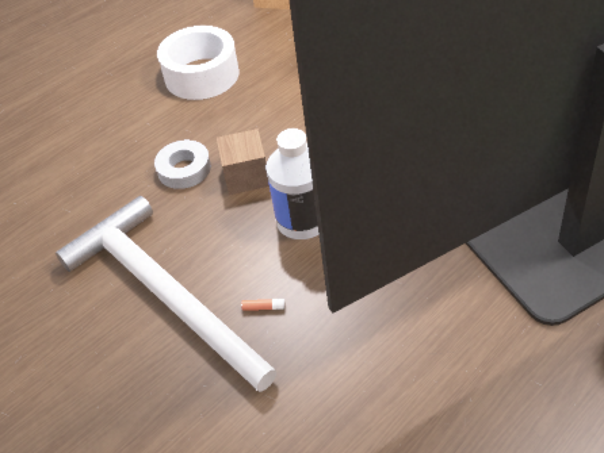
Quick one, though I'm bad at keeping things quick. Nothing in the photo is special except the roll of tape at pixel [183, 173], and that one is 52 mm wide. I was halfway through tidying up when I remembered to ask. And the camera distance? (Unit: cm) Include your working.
Real span = 5.2 cm (your figure)
Endpoints: (157, 172), (207, 156)
Span in the image = √((207 - 157)² + (172 - 156)²) = 52 px
Focal length ≈ 800 px
Distance = focal length · real span / span in the image = 800 · 5.2 / 52 = 80.0 cm
